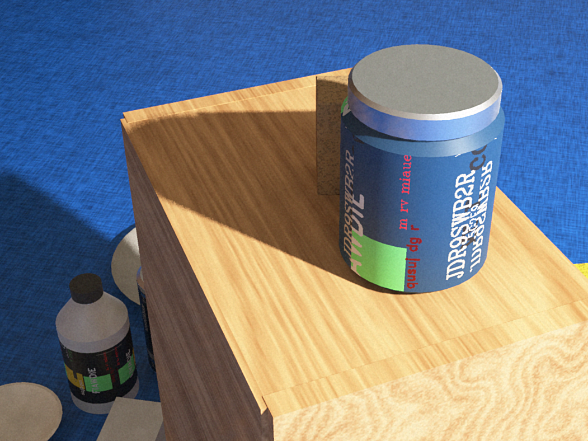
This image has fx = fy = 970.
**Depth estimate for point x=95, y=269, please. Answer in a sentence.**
The z-distance from the camera to point x=95, y=269 is 115.9 centimetres.

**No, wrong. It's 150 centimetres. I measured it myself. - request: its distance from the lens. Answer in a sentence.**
The distance from the camera to point x=95, y=269 is 150 centimetres.

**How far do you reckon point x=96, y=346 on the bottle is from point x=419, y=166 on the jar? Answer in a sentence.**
The distance from point x=96, y=346 on the bottle to point x=419, y=166 on the jar is 70.9 centimetres.

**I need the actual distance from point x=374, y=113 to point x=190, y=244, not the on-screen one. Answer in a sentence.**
Going straight from point x=374, y=113 to point x=190, y=244 covers 19.1 centimetres.

